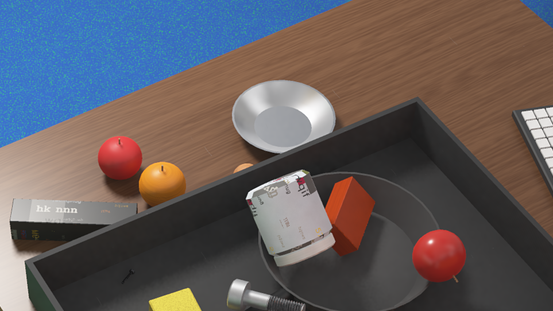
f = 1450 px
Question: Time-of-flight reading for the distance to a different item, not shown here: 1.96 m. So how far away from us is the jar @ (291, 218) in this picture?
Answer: Roughly 1.8 m

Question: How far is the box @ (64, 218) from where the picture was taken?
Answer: Roughly 1.88 m

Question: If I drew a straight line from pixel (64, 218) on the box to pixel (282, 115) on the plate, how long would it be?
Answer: Roughly 0.37 m

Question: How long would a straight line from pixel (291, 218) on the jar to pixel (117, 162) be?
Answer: Roughly 0.28 m

